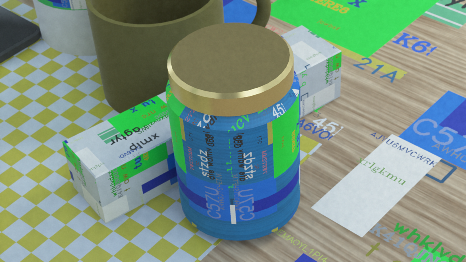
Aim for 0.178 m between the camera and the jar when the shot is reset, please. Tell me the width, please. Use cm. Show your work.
Distance from the camera ≈ 44.0 cm
Endpoints: (171, 132), (299, 130)
Apparent size = sqrt((299 - 171)^2 + (132 - 130)^2) = 128 px
Focal length ≈ 830 px
Physical size = distance from the camera * apparent size / focal length = 44.0 * 128 / 830 = 6.8 cm
